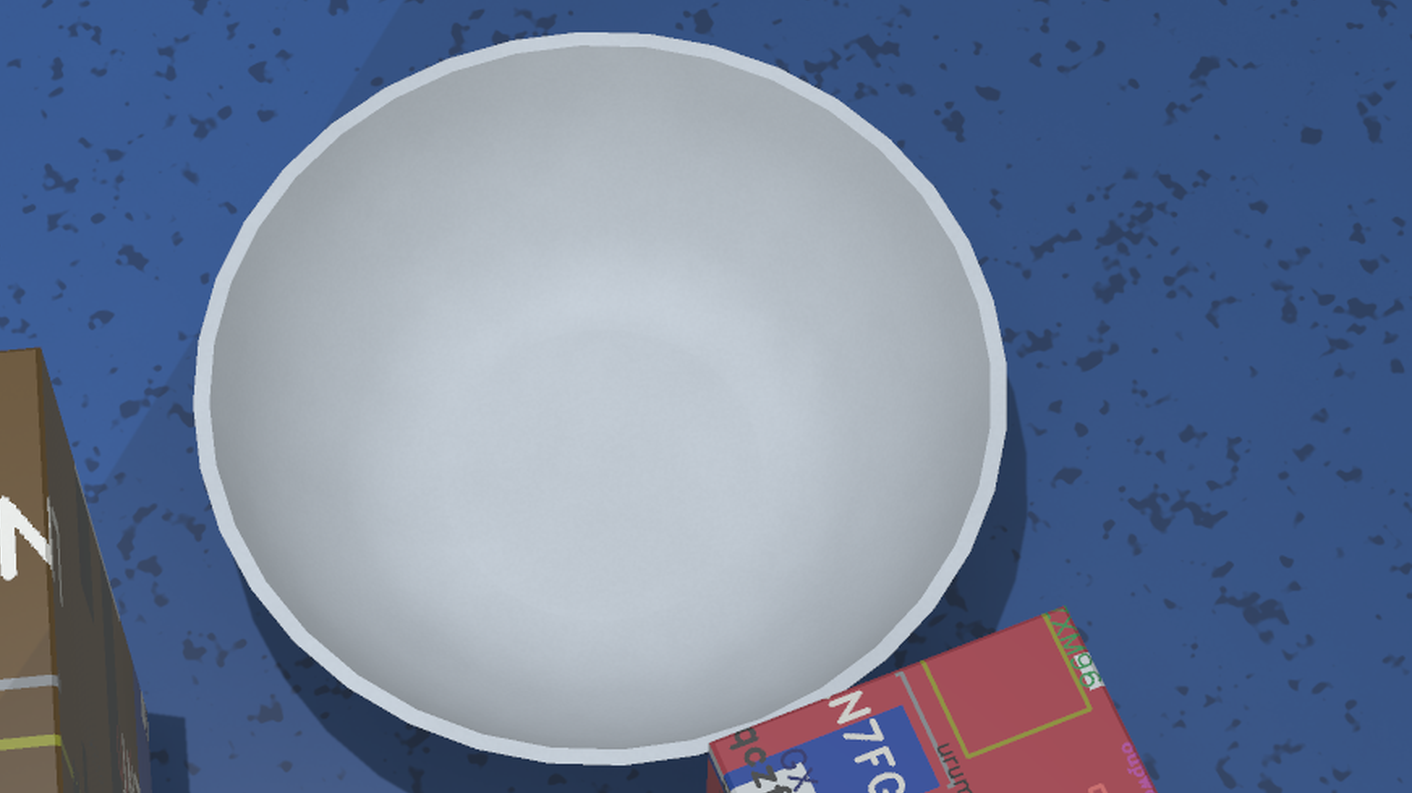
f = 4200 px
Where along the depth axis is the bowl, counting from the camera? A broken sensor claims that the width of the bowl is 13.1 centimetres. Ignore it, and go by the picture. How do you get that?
Real size ~ 15.0 cm
Edge pixels: (236, 557), (963, 232)
Apparent size = sqrt((963 - 236)**2 + (557 - 232)**2) = 796 px
Distance = focal length * real size / apparent size = 4200 * 15.0 / 796 = 79.1 cm
